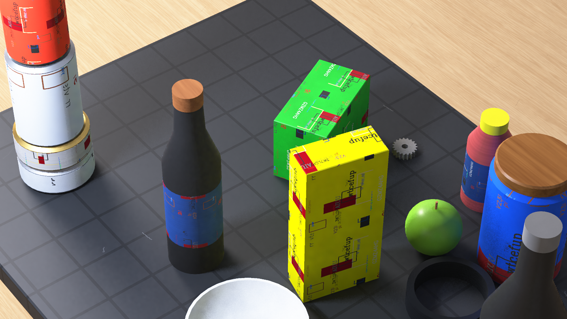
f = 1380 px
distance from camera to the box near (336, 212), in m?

Approximately 1.35 meters

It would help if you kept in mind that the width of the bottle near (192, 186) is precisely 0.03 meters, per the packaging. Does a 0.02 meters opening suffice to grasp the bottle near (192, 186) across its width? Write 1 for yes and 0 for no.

0

